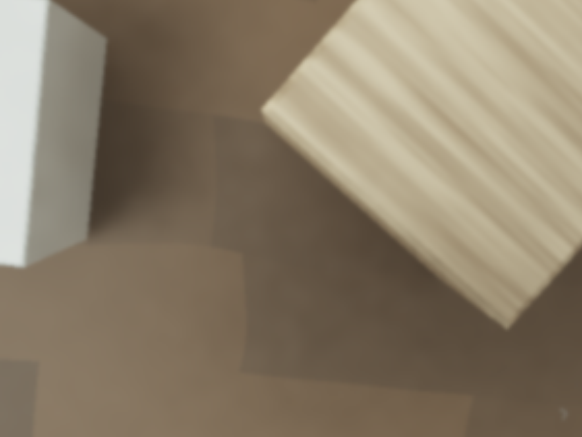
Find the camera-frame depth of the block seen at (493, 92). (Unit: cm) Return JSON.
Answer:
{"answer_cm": 12.3}
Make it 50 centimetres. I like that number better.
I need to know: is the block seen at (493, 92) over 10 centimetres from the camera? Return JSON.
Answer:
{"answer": true}
